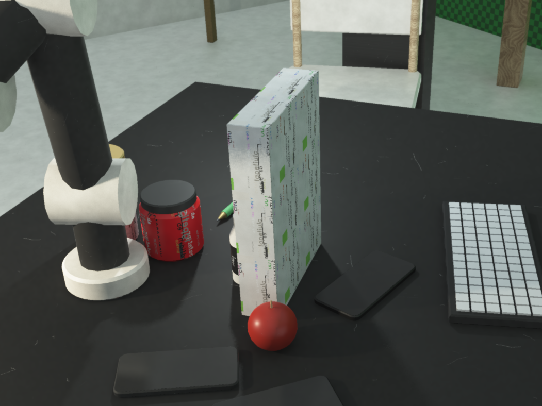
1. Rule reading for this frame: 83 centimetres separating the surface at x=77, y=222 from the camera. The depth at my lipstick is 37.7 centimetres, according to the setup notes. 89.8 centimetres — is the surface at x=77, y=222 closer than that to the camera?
yep
